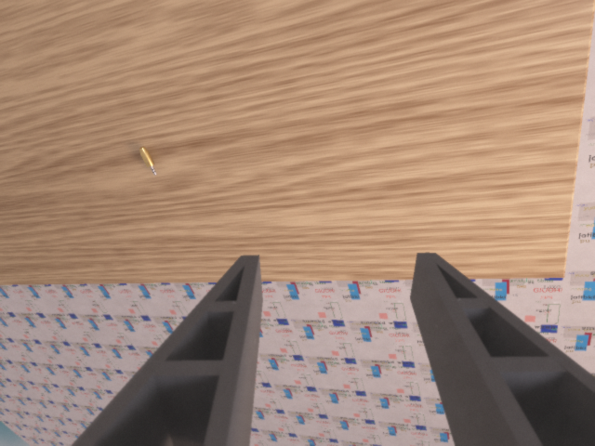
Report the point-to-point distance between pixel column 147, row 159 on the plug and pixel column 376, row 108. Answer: around 28 cm
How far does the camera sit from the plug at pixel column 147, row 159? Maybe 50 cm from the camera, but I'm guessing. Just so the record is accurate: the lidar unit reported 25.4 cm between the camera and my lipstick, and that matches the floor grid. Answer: around 49.5 cm
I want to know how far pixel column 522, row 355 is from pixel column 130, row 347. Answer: around 278.3 cm
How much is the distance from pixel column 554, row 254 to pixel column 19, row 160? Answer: around 68.7 cm
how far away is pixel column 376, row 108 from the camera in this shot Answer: around 39.3 cm
